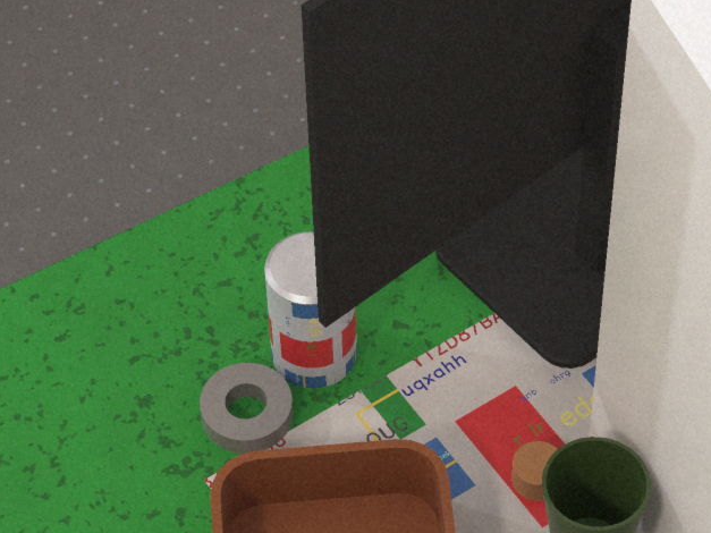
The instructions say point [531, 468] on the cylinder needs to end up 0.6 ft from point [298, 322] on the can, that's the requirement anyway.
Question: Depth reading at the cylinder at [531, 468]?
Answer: Looks like 6.5 ft.

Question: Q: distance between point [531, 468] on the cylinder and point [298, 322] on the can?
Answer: They're about 0.7 ft apart.

